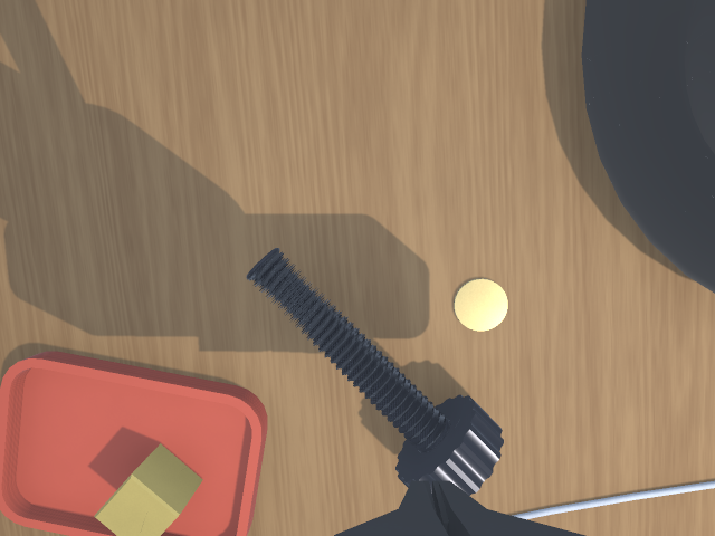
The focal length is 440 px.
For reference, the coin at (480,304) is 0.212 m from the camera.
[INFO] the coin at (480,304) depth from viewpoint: 0.212 m
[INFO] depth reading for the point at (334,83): 0.205 m
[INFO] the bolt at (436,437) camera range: 0.189 m
